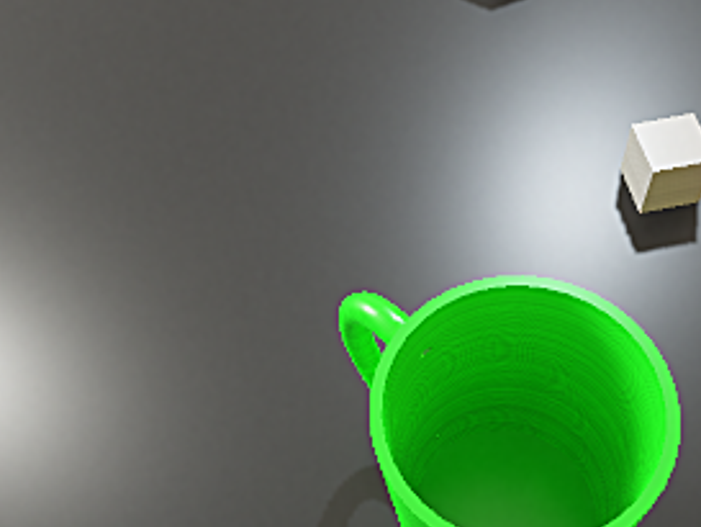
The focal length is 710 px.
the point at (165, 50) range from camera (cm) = 42.6
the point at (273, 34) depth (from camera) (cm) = 42.1
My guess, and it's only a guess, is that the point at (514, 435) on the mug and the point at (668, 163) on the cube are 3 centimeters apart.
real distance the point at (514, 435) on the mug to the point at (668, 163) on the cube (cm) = 13.3
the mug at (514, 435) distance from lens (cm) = 25.9
